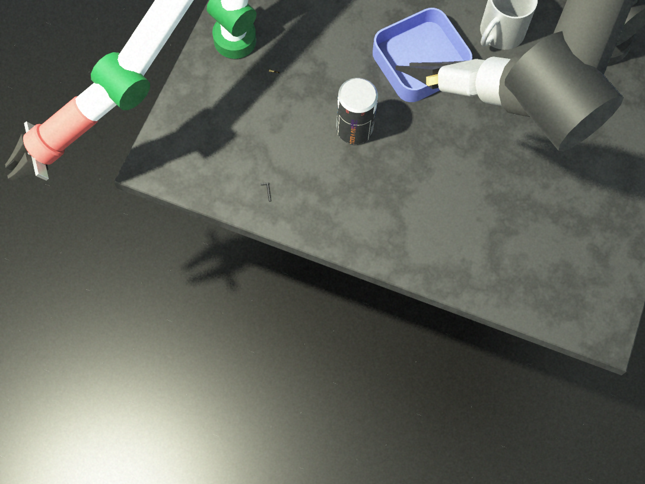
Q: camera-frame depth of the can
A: Roughly 158 cm.
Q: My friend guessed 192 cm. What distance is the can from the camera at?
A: Roughly 158 cm.
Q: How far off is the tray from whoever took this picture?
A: Roughly 177 cm.
